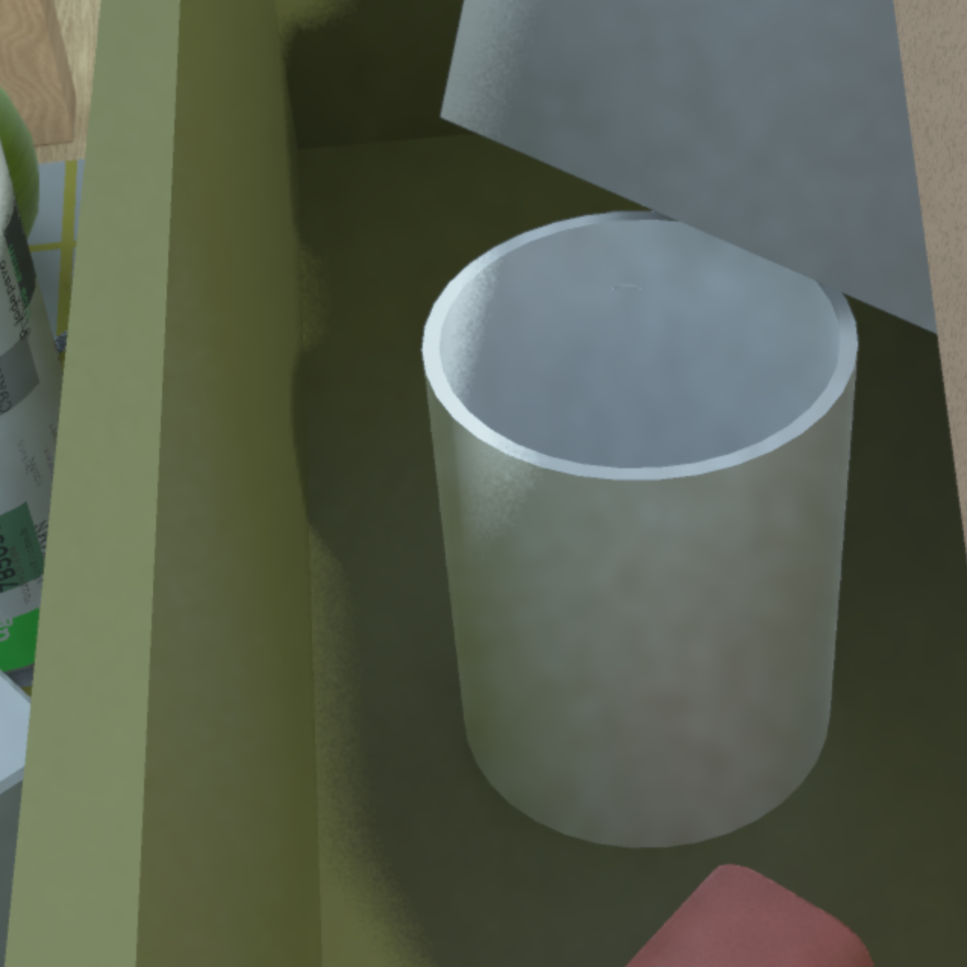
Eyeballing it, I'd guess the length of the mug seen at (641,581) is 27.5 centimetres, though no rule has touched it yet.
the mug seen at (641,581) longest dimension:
12.5 centimetres
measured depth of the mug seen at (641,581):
36.4 centimetres
